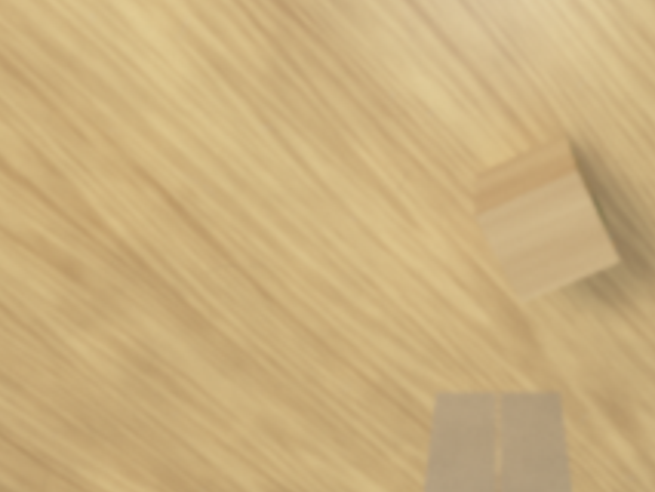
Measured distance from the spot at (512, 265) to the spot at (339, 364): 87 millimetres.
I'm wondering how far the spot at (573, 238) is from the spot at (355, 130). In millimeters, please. 75 millimetres
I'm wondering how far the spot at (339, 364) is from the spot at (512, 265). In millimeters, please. 87 millimetres
